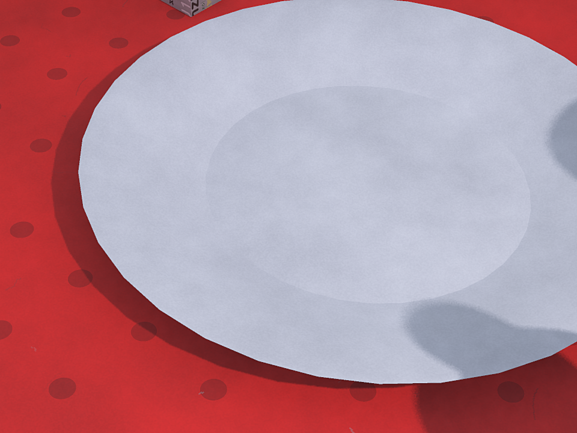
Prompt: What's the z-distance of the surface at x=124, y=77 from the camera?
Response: approx. 47.9 centimetres

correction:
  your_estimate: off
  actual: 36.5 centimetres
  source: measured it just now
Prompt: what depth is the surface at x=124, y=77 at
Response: 36.5 centimetres

